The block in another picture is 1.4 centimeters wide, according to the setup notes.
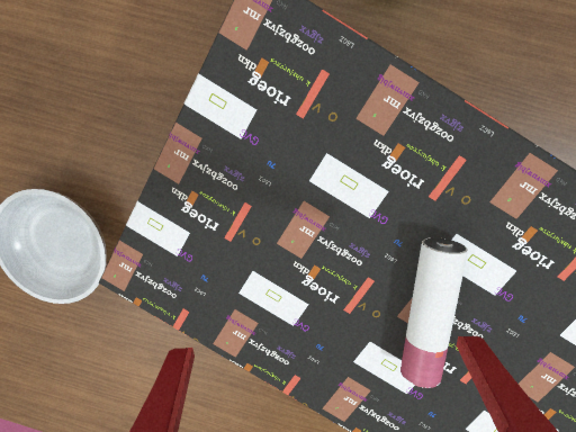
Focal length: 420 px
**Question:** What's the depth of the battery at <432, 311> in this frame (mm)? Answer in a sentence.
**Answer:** The battery at <432, 311> sits about 176 millimeters away.

